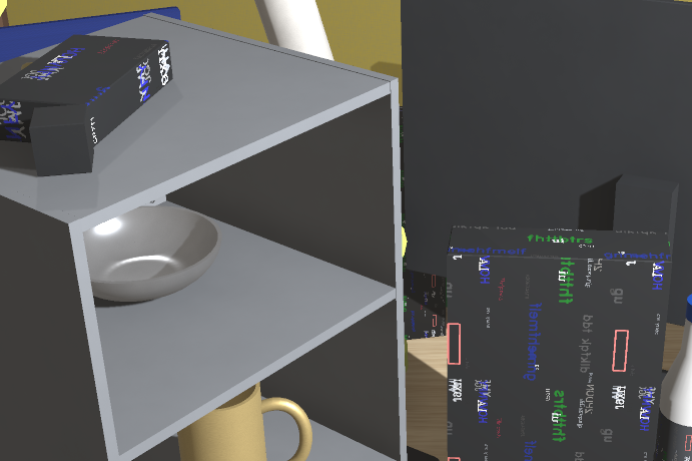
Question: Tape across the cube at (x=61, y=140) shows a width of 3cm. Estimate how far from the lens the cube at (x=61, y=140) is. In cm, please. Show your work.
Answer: True size = 3.0 cm, as given
Edges: (31, 142), (91, 137)
Apparent size = √((91 - 31)² + (142 - 137)²) = 60 px
Focal length ≈ 1300 px
Depth = focal length · true size / apparent size = 1300 · 3.0 / 60 = 65.0 cm
